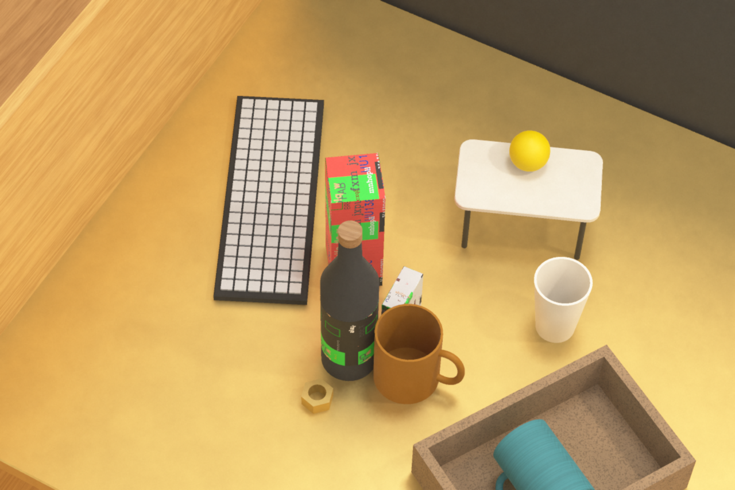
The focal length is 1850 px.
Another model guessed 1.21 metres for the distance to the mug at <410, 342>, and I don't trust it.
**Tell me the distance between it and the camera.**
about 2.51 metres

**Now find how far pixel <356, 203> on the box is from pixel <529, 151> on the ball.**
about 0.27 metres

